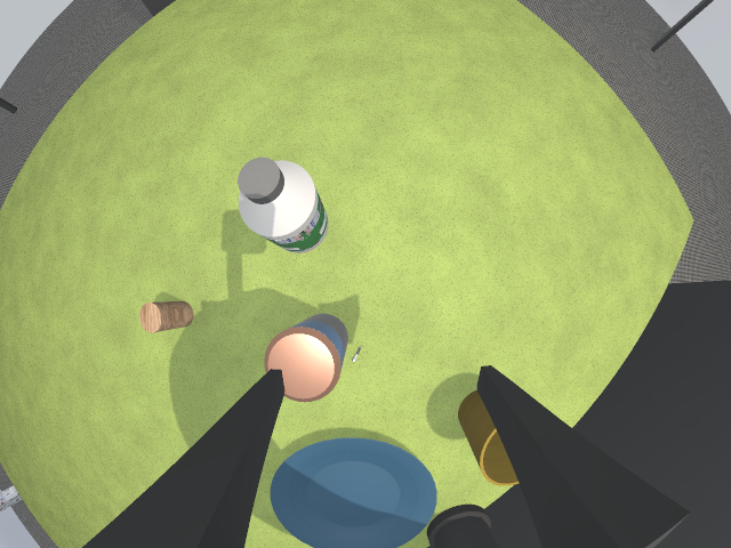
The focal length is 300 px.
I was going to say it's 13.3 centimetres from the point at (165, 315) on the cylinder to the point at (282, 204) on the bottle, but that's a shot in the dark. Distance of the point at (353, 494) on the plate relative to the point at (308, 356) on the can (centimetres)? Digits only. 25.1
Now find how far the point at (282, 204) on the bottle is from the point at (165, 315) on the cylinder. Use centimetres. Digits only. 18.2
